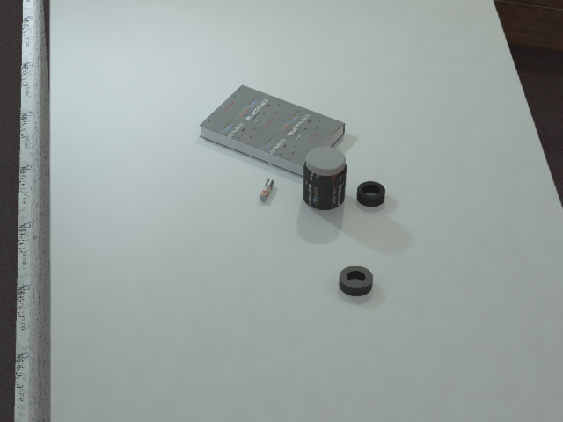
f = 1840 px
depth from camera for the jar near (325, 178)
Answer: 10.7 feet
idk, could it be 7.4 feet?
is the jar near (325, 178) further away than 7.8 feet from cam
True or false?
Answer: true
